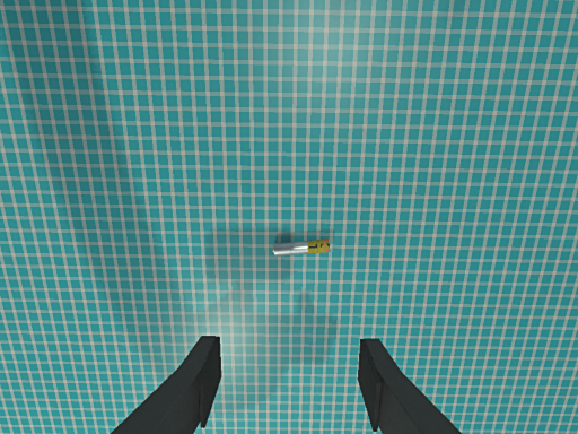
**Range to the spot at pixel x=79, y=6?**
~0.192 m

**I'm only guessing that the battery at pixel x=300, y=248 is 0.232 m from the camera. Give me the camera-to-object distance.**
~0.222 m

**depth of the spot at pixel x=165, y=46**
~0.198 m

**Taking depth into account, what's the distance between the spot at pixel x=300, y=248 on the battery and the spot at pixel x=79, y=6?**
~0.226 m

